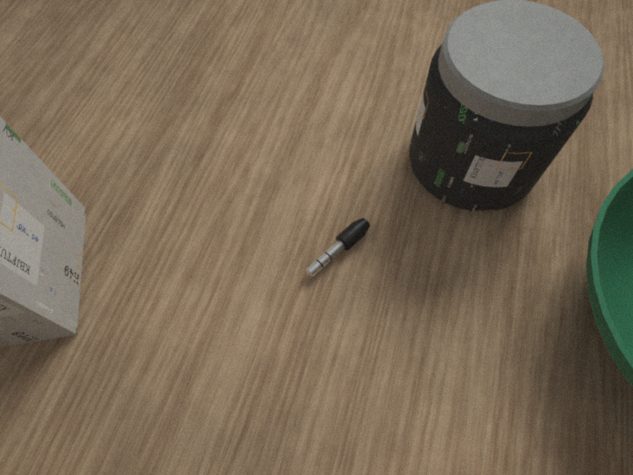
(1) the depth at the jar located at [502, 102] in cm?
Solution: around 21.9 cm
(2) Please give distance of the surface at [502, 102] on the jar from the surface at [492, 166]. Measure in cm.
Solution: around 4.4 cm
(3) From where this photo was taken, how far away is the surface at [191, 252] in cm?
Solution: around 29.4 cm
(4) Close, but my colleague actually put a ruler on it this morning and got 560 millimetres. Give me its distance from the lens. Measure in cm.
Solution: 56 cm
